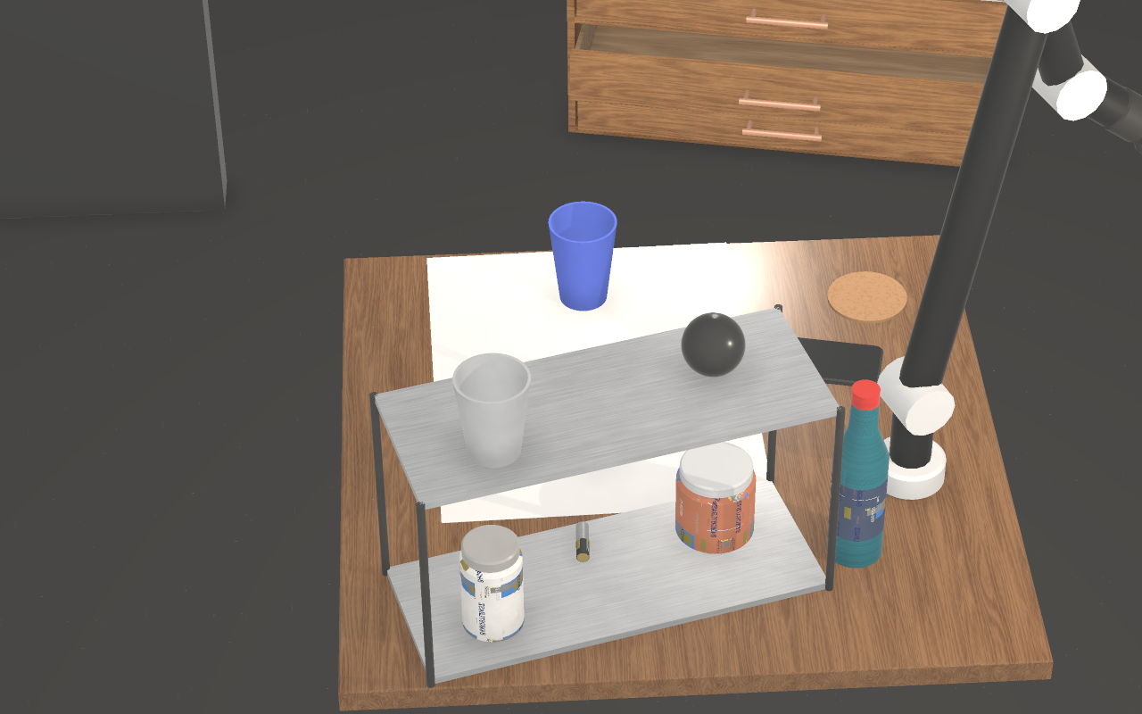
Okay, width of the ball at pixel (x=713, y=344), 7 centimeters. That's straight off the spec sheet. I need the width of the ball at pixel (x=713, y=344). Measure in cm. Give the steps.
True size: about 7.0 cm (as stated)
So the width is 7.0 cm.
